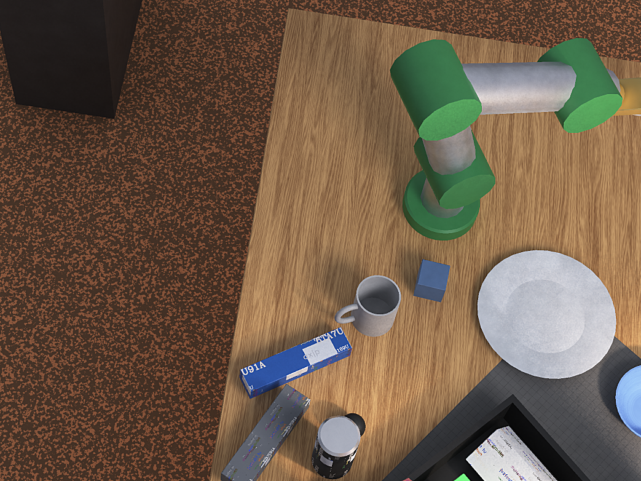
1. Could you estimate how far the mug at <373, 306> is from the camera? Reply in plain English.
Close to 2.23 meters.
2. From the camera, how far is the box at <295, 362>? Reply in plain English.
2.14 meters.
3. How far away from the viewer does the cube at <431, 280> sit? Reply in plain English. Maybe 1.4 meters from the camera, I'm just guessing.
2.21 meters from the camera.
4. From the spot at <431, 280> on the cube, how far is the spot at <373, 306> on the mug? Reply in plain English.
Around 0.11 meters, point to point.
